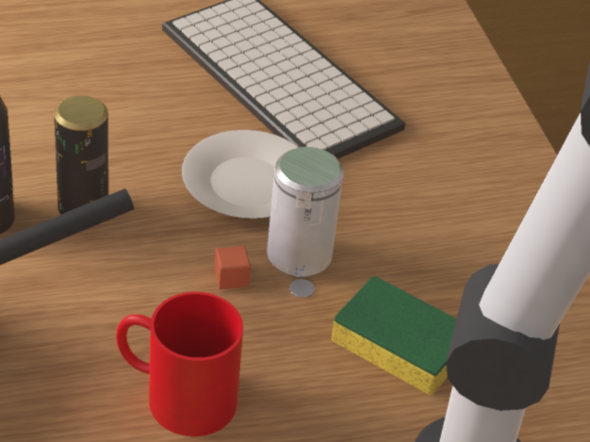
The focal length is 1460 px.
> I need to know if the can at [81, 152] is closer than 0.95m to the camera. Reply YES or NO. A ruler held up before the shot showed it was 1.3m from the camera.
NO
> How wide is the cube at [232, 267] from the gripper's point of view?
0.03m
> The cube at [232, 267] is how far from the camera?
1.29m
